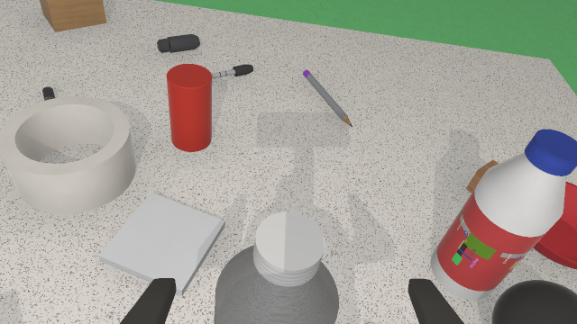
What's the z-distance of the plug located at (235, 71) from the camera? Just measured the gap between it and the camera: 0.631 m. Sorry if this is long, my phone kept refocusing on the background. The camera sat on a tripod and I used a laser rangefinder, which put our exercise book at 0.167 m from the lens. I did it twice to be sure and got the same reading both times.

0.631 m

